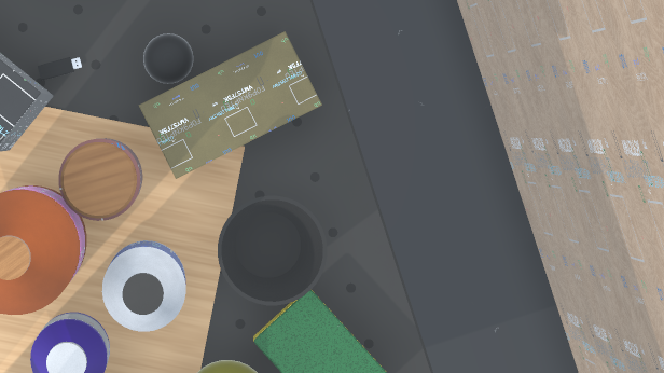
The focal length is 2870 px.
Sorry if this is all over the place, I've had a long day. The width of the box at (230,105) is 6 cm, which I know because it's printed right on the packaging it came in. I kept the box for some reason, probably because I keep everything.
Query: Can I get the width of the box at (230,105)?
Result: 6 cm
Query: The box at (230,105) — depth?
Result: 210 cm
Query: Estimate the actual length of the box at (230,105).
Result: 12 cm
